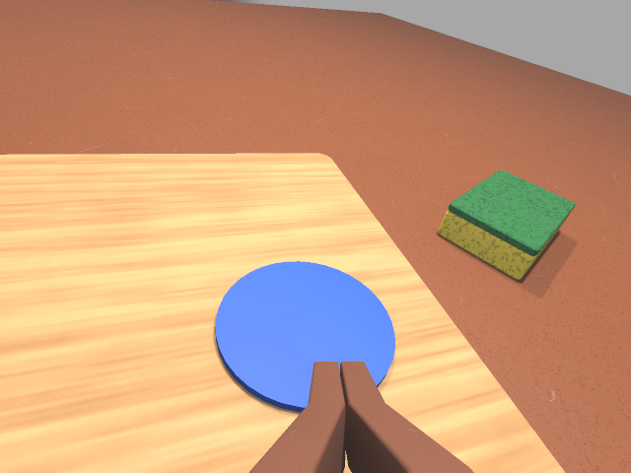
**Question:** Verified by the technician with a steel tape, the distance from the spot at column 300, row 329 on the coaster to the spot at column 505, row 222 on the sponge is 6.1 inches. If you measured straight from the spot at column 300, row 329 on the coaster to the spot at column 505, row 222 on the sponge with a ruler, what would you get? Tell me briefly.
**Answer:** It comes to 6.1 inches.

